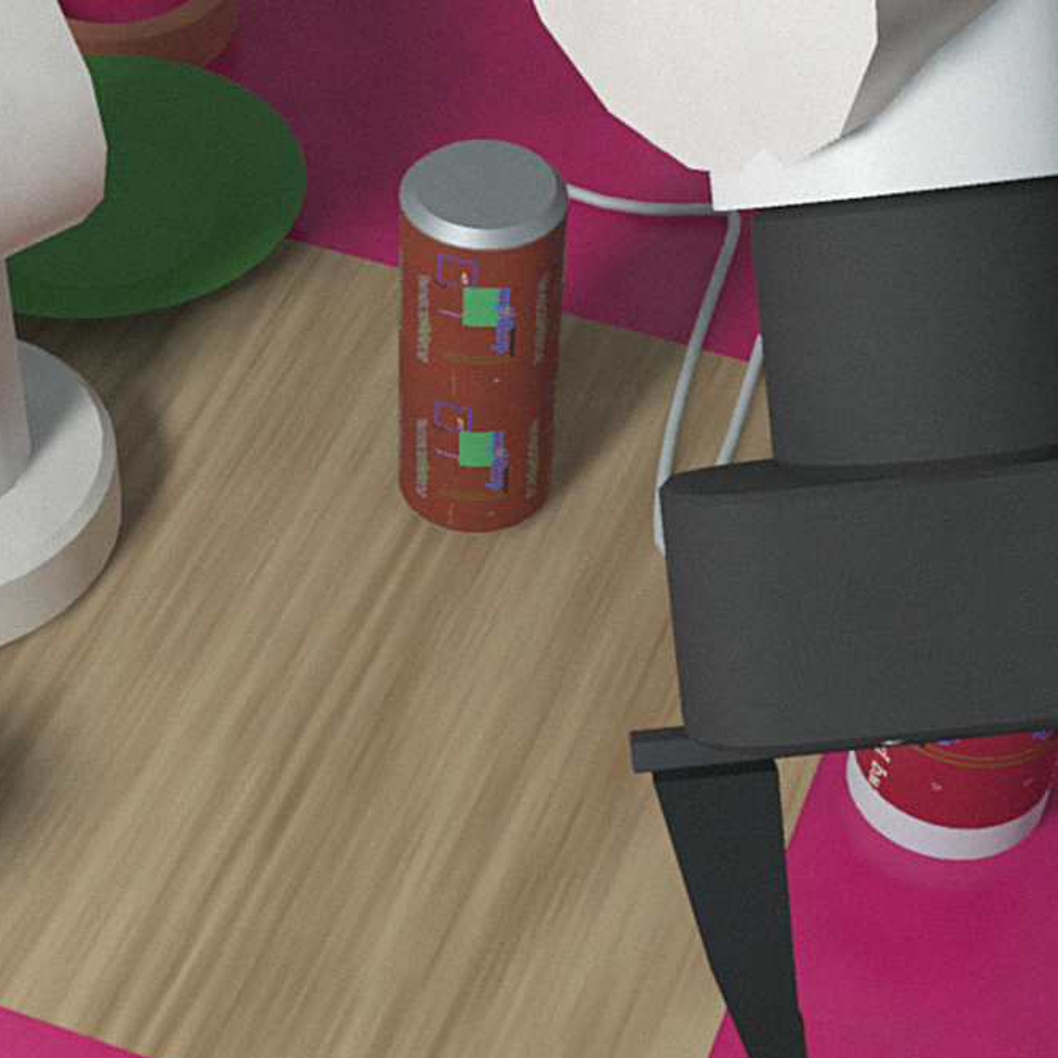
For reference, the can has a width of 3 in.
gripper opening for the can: 3 in
